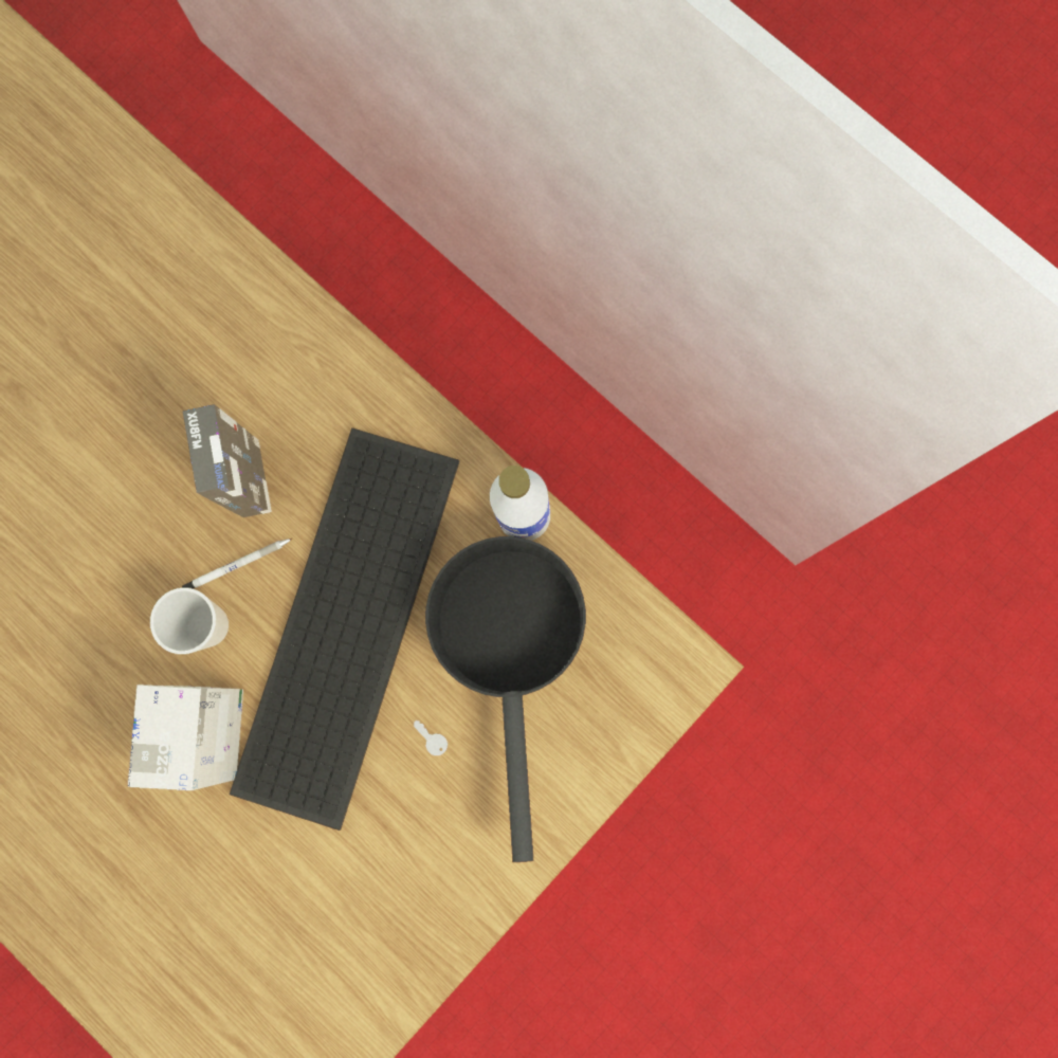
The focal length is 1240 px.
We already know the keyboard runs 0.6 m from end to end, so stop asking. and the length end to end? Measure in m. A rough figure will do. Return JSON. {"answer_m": 0.6}
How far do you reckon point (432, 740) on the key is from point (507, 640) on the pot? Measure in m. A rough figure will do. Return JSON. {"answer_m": 0.2}
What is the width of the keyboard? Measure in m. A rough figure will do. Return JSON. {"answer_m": 0.2}
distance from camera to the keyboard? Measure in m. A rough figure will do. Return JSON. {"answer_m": 1.9}
